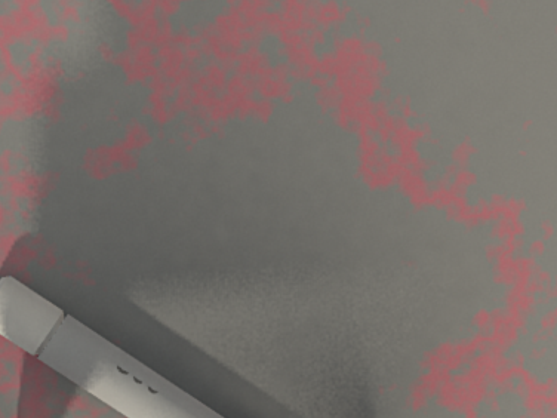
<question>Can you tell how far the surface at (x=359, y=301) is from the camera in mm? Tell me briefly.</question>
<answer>Measured from the camera, the surface at (x=359, y=301) is 144 millimetres away.</answer>
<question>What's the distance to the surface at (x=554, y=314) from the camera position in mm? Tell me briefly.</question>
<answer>The surface at (x=554, y=314) sits 152 millimetres from the camera.</answer>
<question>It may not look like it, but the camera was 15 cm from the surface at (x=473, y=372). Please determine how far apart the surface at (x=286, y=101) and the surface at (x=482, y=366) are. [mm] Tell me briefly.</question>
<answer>The straight-line distance between the surface at (x=286, y=101) and the surface at (x=482, y=366) is 68 millimetres.</answer>
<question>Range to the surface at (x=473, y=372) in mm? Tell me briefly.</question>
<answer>The surface at (x=473, y=372) is at a depth of 150 millimetres.</answer>
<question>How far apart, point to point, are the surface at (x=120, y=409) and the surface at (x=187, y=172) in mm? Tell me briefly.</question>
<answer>The straight-line distance between the surface at (x=120, y=409) and the surface at (x=187, y=172) is 46 millimetres.</answer>
